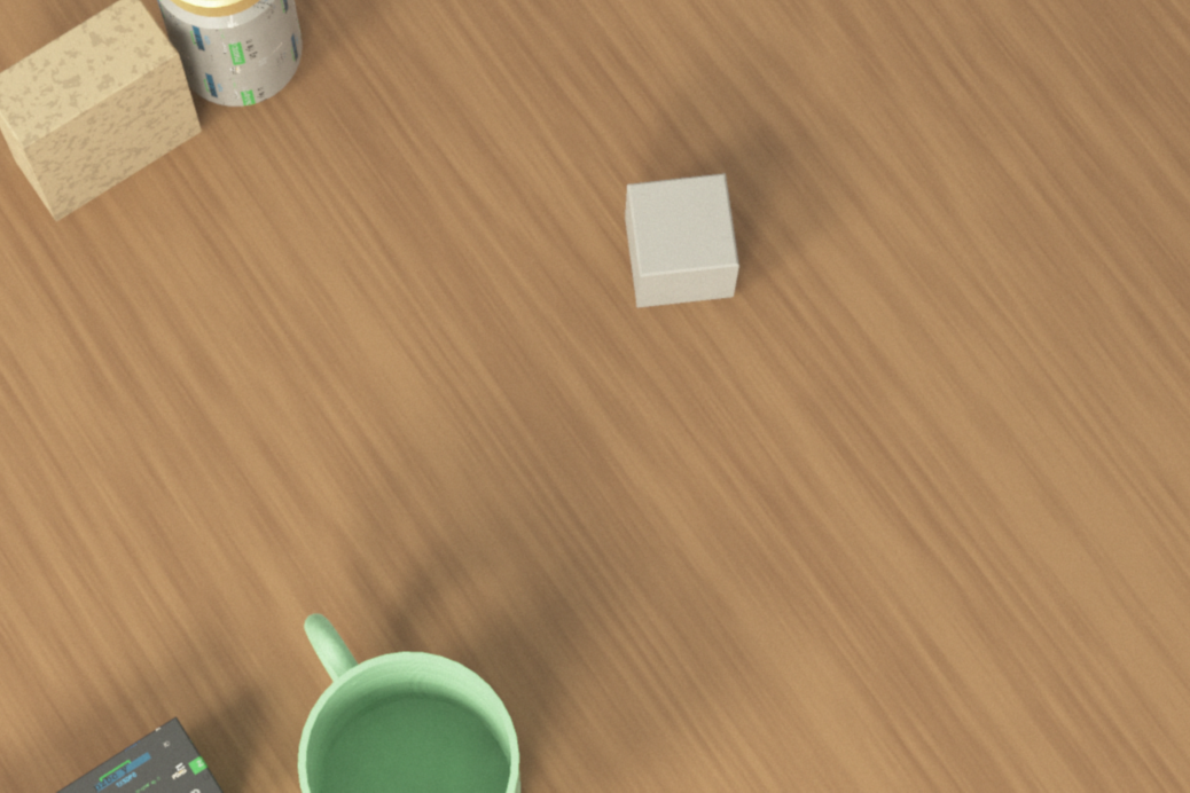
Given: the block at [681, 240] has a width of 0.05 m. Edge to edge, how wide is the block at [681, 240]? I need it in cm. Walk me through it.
True size = 5.0 cm, as given
Answer: 5.0 cm
